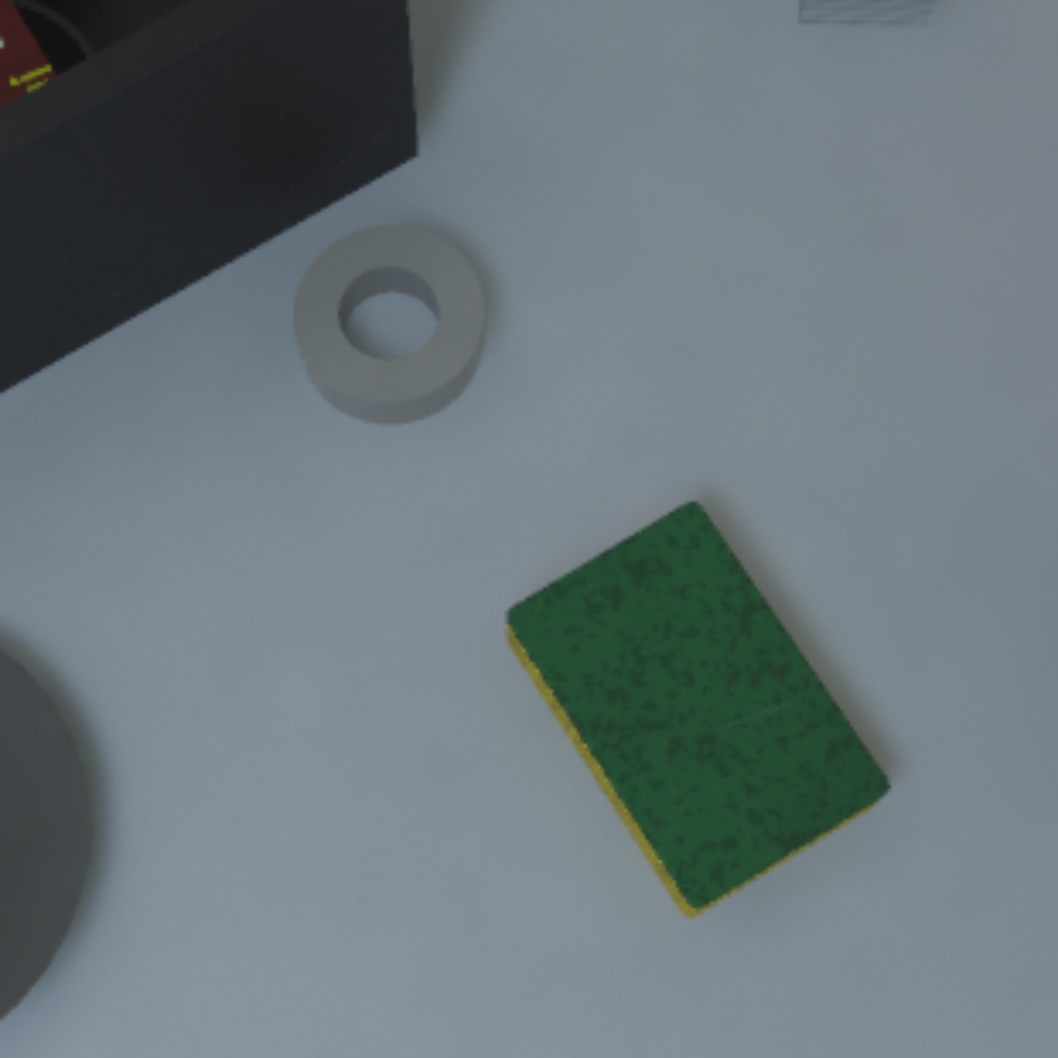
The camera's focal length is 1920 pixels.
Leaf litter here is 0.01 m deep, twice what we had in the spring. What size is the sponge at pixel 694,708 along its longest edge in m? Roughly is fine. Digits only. 0.11
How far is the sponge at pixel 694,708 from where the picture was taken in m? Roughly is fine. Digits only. 0.57
